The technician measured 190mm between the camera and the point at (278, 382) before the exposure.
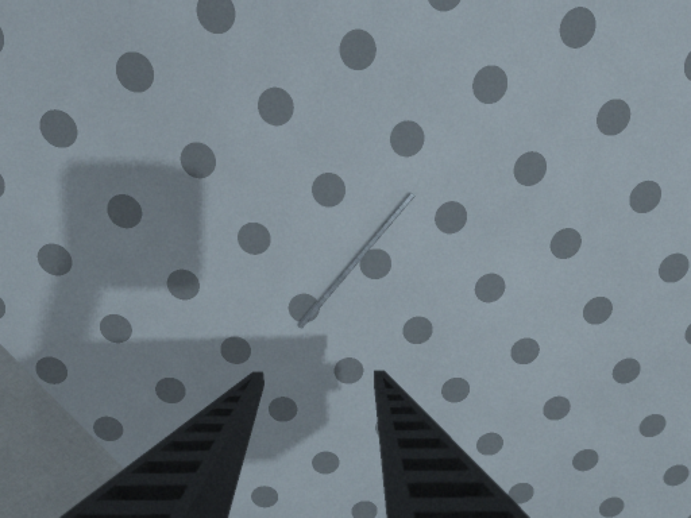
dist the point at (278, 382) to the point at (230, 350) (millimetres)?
33mm.

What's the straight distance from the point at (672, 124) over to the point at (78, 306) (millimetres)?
311mm.

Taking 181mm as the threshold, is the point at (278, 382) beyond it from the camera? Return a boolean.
True

